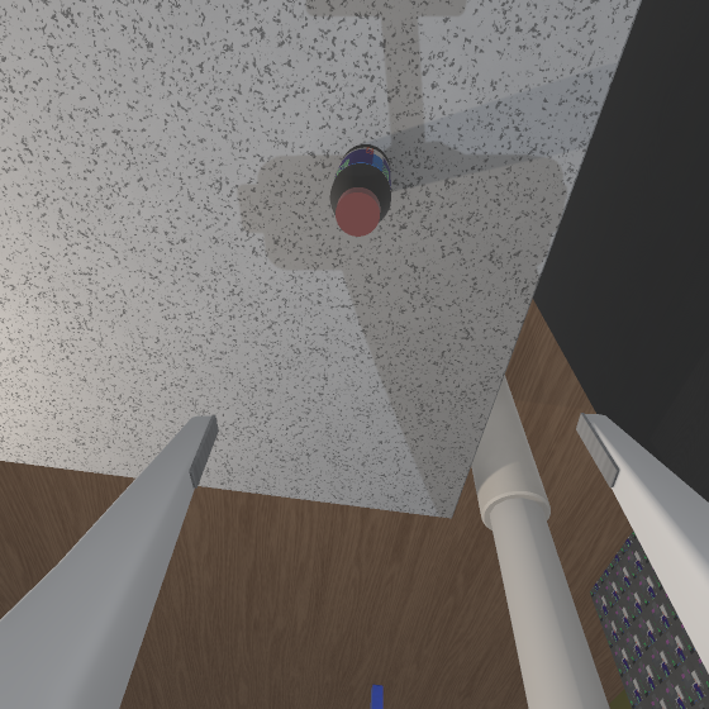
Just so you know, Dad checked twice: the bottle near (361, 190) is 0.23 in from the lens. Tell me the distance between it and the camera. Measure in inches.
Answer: 0.23 in can't be right. It looks like about 13 in.
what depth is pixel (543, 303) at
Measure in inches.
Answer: 50 in
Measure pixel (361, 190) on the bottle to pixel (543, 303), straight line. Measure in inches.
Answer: 43 in
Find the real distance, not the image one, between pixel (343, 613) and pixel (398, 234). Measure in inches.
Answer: 97 in
